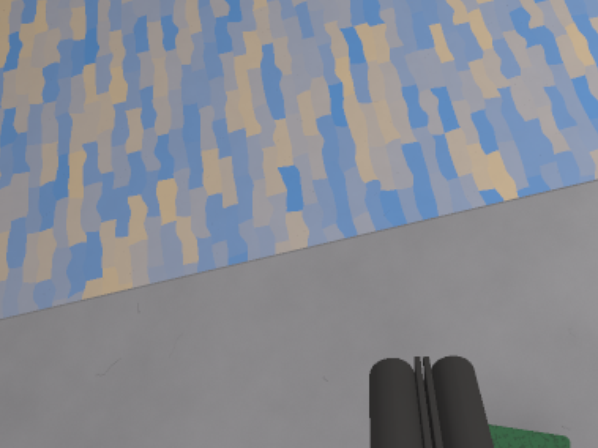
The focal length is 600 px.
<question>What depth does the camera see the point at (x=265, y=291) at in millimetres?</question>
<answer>Approximately 405 millimeters.</answer>
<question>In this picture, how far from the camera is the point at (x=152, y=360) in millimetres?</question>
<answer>Approximately 404 millimeters.</answer>
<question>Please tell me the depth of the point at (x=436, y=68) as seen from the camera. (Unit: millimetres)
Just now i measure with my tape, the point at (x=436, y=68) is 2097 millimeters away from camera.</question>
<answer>2097 millimeters.</answer>
